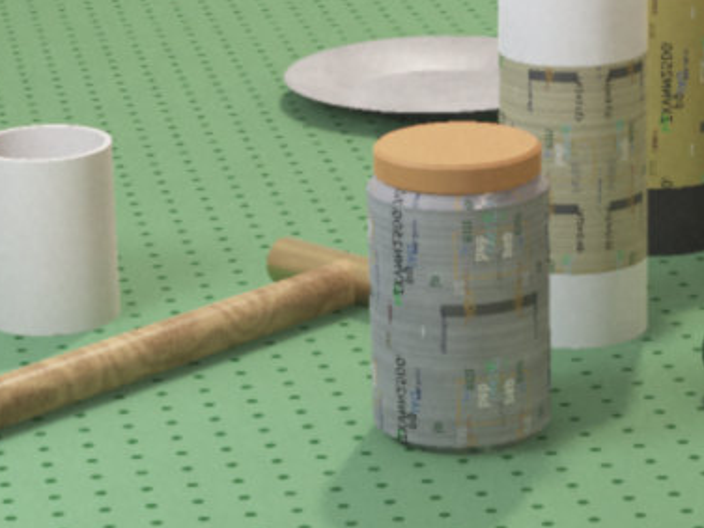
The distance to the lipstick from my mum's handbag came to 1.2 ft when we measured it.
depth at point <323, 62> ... 7.3 ft
